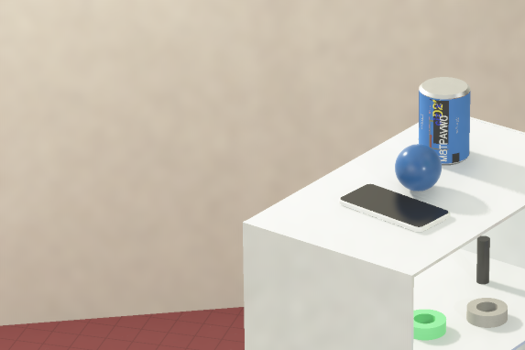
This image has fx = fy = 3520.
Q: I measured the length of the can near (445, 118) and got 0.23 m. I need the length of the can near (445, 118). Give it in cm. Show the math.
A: Physical size = 23.0 cm, as given
There's nothing to calculate: the length is 23.0 cm.
